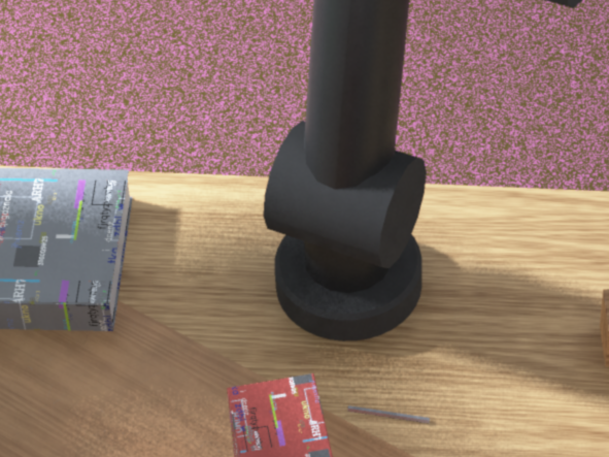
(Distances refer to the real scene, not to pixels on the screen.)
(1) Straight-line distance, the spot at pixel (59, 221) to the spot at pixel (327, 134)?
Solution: About 0.29 m
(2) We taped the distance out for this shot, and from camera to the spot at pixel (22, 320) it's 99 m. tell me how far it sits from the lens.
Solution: That 99 m doesn't fit this picture. I'd estimate 1.92 m.
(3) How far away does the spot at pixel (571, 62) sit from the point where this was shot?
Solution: About 3.17 m
